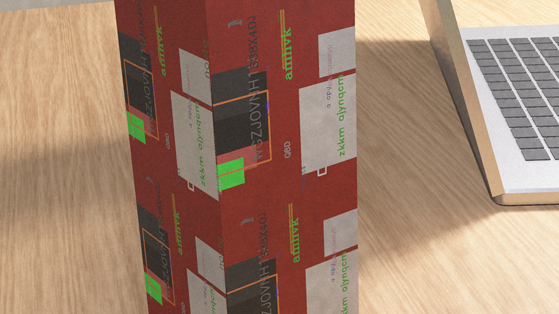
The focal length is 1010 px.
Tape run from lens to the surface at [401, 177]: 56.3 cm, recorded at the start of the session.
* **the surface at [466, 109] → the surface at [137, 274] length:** 18.5 cm
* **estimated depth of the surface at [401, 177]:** 56.3 cm
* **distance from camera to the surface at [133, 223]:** 52.5 cm
